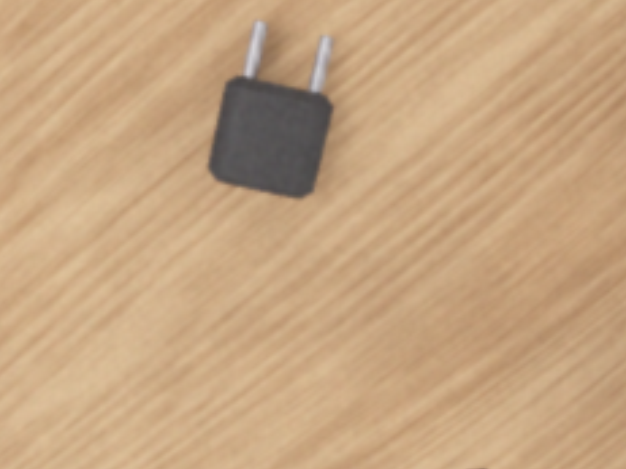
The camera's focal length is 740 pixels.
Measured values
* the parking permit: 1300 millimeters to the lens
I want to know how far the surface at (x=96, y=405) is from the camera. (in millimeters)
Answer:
235
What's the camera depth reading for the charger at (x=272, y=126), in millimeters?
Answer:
200
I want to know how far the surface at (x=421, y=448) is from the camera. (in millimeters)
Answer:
252
